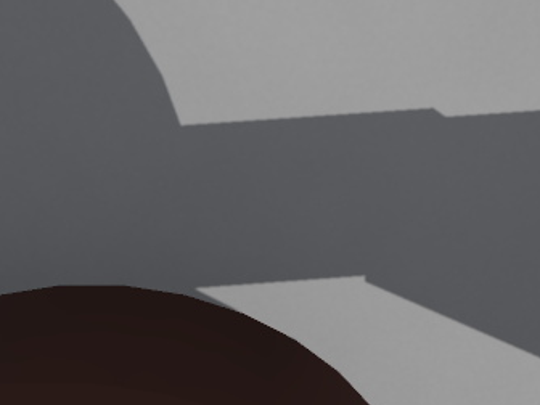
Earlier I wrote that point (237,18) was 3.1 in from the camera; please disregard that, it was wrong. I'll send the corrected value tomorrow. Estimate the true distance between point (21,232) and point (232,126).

1.2 in

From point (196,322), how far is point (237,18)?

1.5 in

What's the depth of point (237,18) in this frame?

3.6 in

